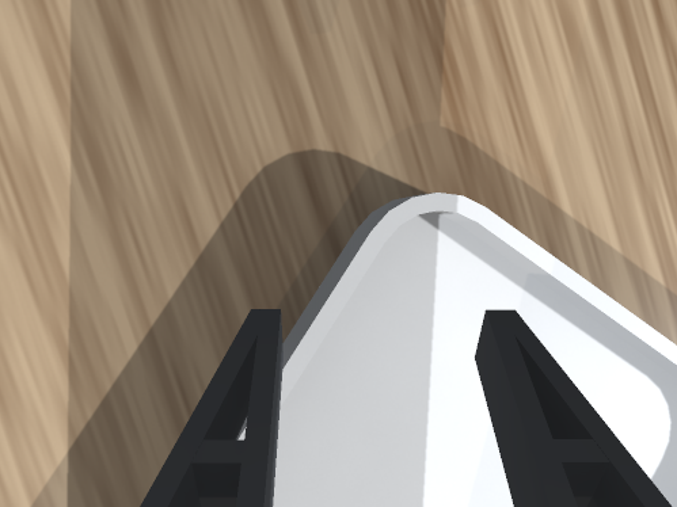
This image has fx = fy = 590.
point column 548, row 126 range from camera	17.2 centimeters
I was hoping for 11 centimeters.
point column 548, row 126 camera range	17.2 centimeters
